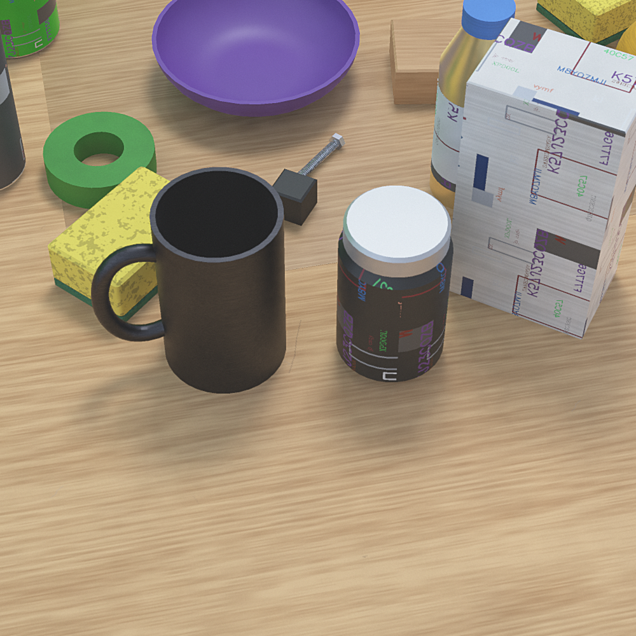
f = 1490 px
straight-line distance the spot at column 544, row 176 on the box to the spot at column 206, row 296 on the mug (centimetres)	19
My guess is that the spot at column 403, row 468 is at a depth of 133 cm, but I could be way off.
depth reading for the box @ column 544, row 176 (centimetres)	79
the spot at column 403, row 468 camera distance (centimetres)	81
